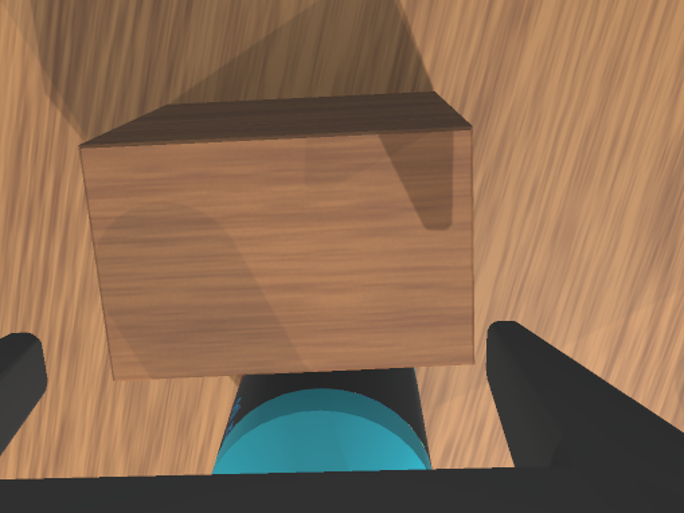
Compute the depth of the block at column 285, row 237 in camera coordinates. 16.2 cm.
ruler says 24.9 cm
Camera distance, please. 24.9 cm.
